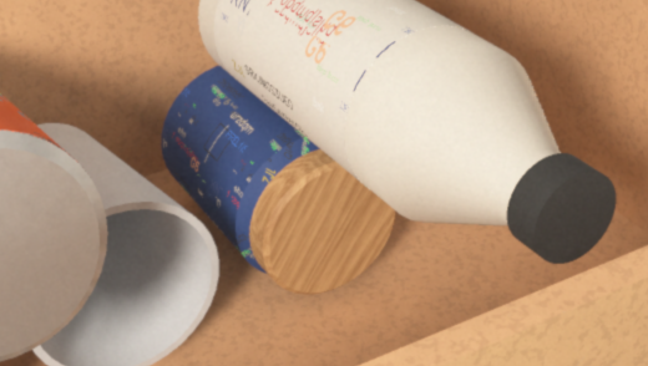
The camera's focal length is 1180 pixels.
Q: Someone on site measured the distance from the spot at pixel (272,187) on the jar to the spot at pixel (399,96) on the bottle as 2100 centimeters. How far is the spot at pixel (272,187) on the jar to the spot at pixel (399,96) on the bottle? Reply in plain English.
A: It looks closer to 9.8 centimeters, so I'd double-check that 2100 centimeters.
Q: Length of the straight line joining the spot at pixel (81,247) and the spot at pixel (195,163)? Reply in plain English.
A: Looks like 13.6 centimeters.
